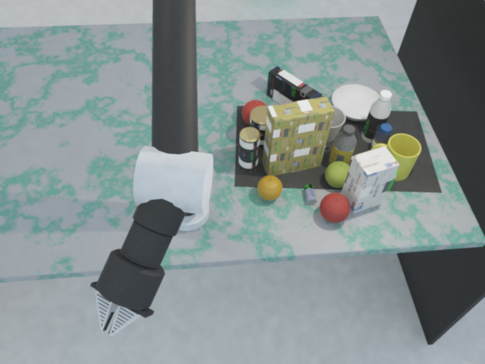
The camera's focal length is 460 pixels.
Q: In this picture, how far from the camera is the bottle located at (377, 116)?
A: 1.28 m.
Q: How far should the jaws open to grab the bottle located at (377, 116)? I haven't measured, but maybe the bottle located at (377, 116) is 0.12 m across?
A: 0.05 m.
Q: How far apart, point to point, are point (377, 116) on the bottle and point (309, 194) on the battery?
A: 0.3 m.
